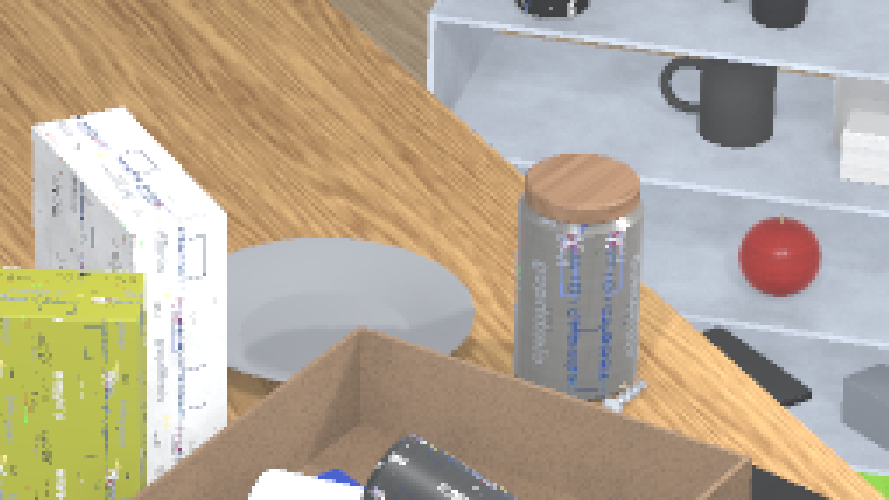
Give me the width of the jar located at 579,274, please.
Just about 0.08 metres.
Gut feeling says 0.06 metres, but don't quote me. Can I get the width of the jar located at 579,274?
Looks like 0.08 metres.
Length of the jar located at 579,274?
around 0.16 metres
